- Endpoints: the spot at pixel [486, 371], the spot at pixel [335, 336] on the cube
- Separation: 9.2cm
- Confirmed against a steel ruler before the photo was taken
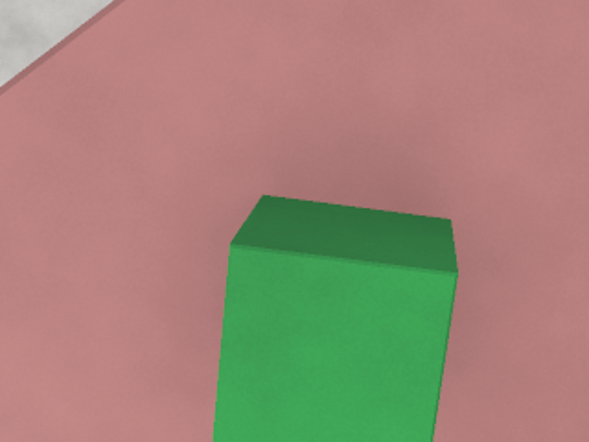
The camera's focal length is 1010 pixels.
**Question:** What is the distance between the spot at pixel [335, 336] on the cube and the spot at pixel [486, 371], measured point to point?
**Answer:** 9.2cm

